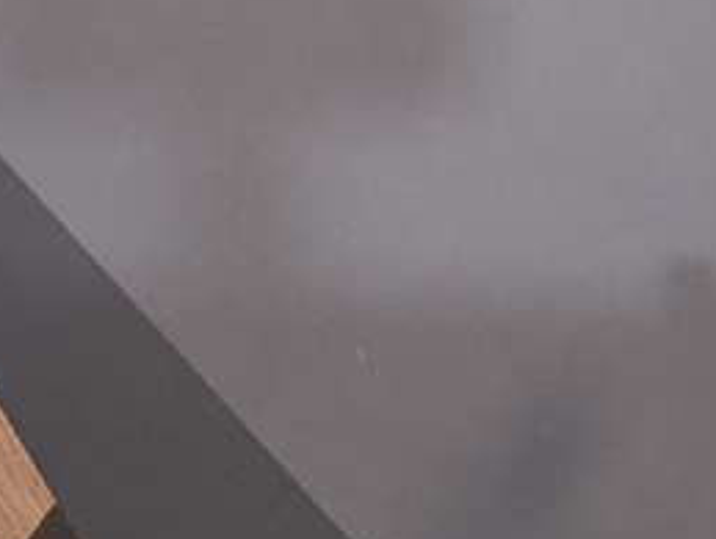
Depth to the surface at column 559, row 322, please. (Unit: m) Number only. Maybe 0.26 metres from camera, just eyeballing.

0.133

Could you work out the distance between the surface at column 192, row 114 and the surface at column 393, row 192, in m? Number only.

0.038

